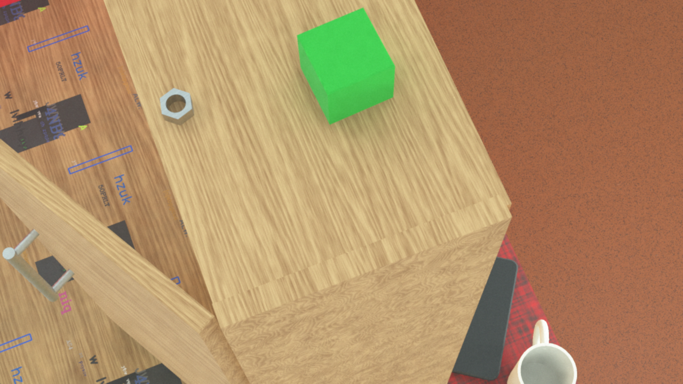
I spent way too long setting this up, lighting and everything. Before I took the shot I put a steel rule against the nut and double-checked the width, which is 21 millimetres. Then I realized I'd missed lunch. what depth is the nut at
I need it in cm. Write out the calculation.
Physical size = 2.1 cm (from the question)
Edge pixels: (161, 108), (192, 104)
Size in the image = √((192 - 161)² + (108 - 104)²) = 31 px
Focal length ≈ 1080 px
Distance from the camera = focal length · physical size / size in the image = 1080 · 2.1 / 31 = 73.2 cm
